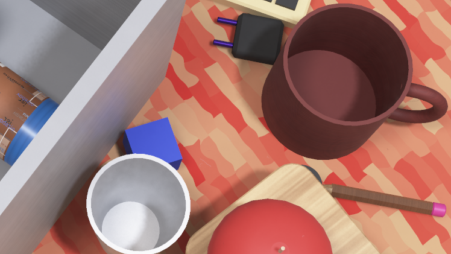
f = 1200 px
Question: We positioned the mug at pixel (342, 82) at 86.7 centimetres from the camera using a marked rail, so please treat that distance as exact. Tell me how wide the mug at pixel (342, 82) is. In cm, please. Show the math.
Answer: Distance from the camera ≈ 86.7 cm (your figure)
Endpoints: (262, 109), (409, 51)
Apparent span = √((409 − 262)² + (109 − 51)²) = 158 px
True span = distance from the camera × apparent span ÷ focal length = 86.7 × 158 ÷ 1200 = 11.4 cm
